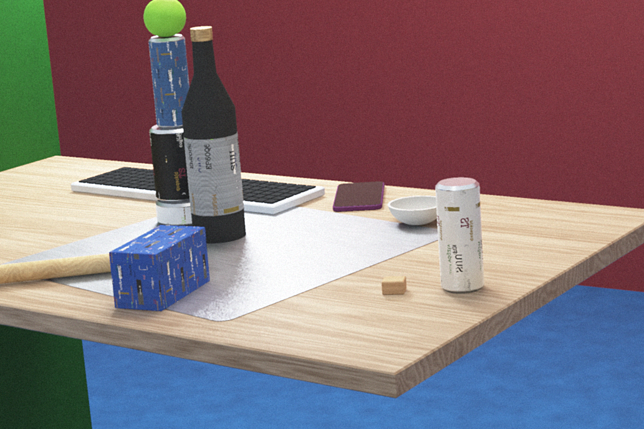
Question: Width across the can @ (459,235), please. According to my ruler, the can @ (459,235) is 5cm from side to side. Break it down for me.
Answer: True size ≈ 5.0 cm (your figure)
Answer: 5.0 cm
